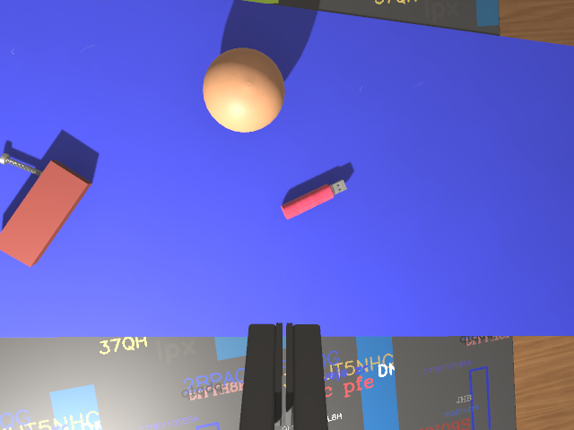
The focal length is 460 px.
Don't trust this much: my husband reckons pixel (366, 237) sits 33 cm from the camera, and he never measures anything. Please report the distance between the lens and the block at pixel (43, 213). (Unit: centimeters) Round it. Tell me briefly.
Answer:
Looks like 32 cm.
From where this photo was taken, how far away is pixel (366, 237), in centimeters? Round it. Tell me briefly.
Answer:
Around 38 cm.
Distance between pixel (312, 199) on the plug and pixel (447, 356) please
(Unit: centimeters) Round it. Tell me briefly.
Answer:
Estimated: 19 cm.
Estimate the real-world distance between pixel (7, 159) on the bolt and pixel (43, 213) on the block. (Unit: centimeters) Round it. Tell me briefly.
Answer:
Around 4 cm, point to point.
